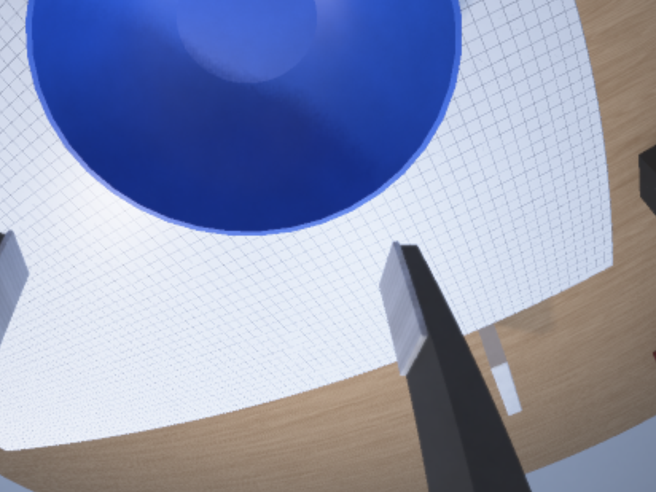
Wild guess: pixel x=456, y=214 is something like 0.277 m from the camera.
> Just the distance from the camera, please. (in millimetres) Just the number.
329
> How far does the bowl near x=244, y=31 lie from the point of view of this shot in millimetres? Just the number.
223
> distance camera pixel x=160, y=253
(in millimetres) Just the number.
329
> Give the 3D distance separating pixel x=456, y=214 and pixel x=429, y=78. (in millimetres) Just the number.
146
